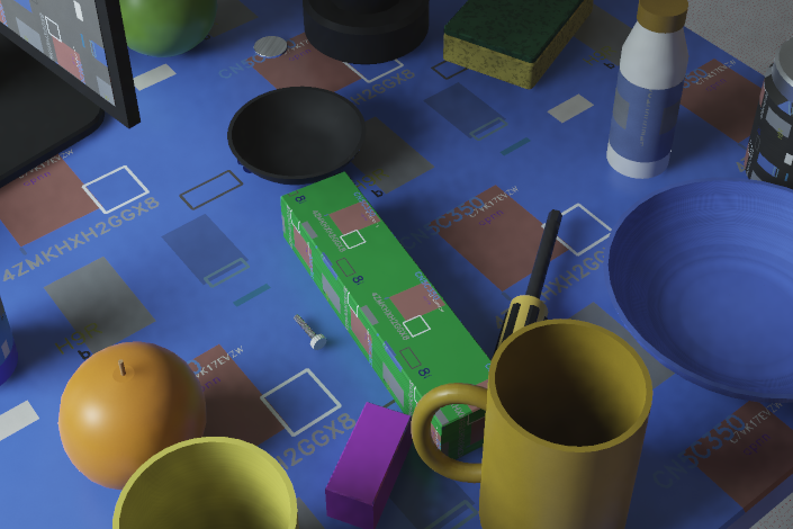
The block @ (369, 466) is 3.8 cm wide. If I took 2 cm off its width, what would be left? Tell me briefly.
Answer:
That comes to 1.8 cm.
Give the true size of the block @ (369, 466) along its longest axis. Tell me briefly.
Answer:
7.8 cm end to end.
